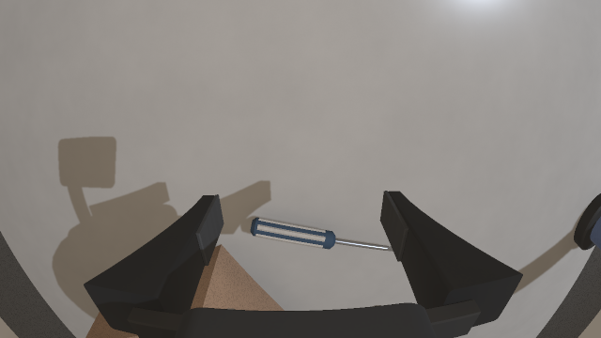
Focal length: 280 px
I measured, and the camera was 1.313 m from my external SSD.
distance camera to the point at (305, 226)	0.225 m
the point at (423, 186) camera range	0.221 m
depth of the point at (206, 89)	0.184 m
